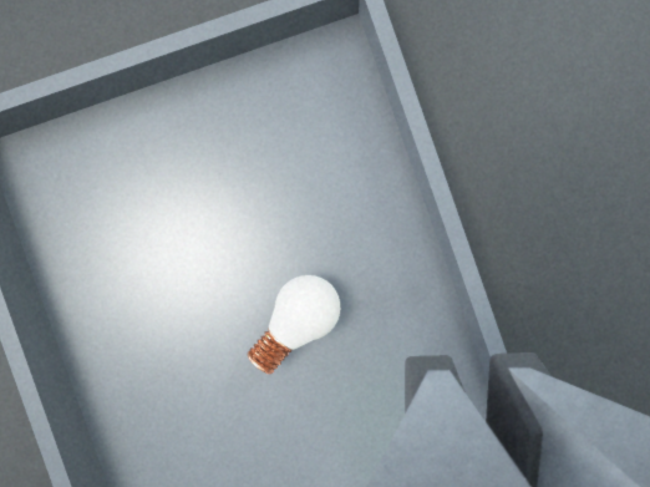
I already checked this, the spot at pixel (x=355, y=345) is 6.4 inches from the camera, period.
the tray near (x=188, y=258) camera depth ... 6.5 inches
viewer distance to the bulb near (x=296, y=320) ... 5.7 inches
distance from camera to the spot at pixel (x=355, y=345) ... 6.4 inches
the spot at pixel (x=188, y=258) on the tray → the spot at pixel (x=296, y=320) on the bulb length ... 1.8 inches
